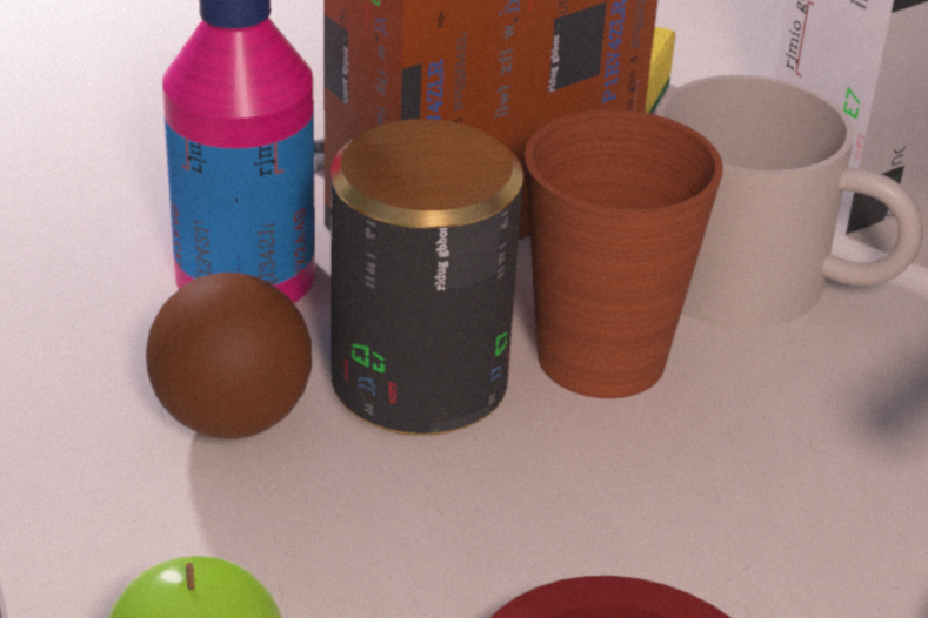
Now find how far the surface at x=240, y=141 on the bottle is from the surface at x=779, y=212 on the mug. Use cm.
22.6
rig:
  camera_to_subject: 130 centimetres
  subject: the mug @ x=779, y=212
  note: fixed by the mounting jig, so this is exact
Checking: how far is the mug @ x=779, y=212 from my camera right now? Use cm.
130
